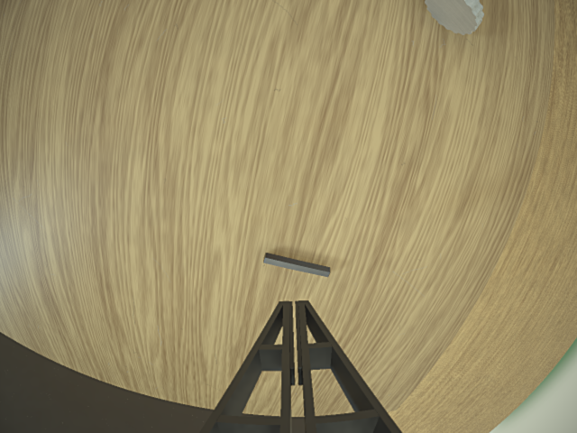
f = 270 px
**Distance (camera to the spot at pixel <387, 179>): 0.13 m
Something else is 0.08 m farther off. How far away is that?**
0.21 m

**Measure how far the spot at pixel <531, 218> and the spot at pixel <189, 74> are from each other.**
1.611 m

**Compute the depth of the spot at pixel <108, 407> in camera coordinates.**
0.347 m

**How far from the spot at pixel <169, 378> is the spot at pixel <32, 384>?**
0.485 m

